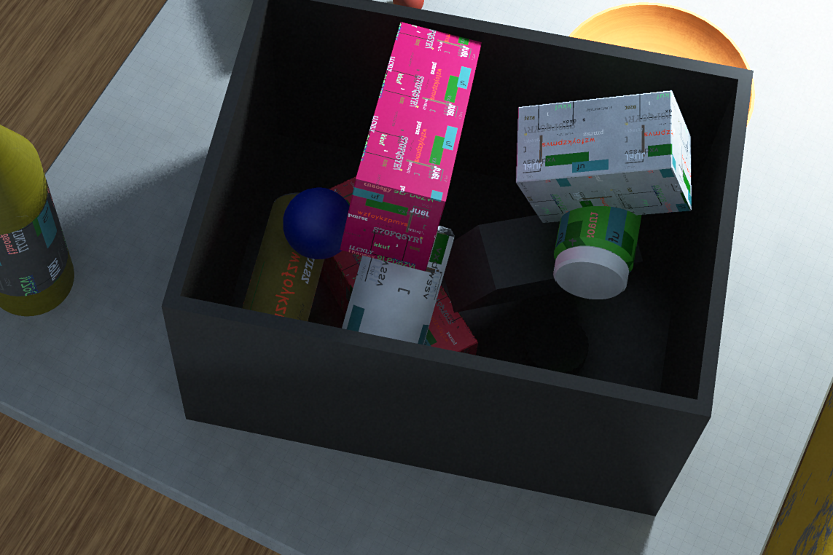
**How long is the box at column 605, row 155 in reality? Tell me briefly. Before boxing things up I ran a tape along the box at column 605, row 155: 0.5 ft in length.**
Using the given value, 0.5 ft.

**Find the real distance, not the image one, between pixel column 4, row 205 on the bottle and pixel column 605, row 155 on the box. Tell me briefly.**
Straight line: 1.7 ft.

